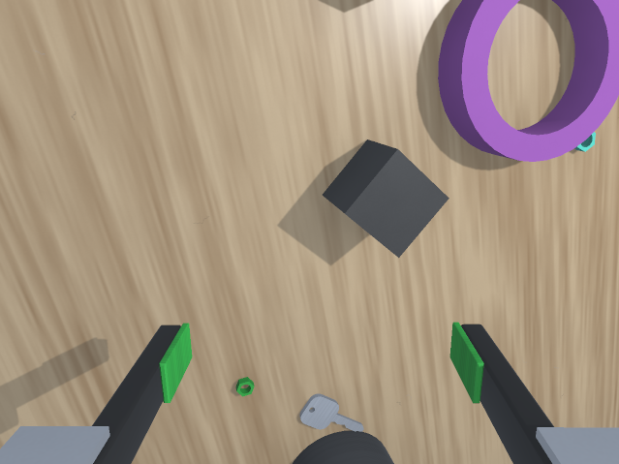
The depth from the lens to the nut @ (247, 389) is 29 centimeters.
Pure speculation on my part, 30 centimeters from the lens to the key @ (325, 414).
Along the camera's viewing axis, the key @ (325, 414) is 31 centimeters out.
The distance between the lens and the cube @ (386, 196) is 23.2 centimeters.
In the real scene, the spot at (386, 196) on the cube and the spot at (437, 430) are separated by 20.7 centimeters, point to point.
